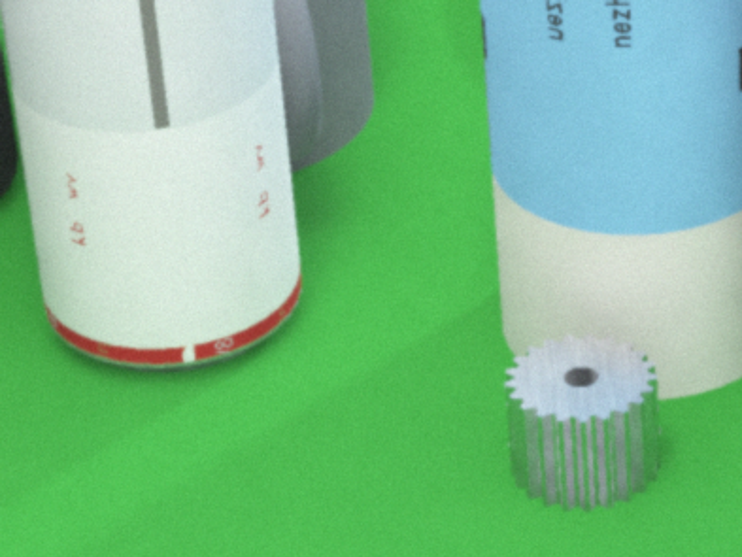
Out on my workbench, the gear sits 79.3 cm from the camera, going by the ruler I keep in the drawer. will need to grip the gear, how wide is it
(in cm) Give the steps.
Distance ≈ 79.3 cm (as stated)
Opposite edges: (507, 427), (658, 417)
Span in the image = √((658 − 507)² + (427 − 417)²) = 151 px
Focal length ≈ 4080 px
Real span = distance × span in the image / focal length = 79.3 × 151 / 4080 = 2.9 cm
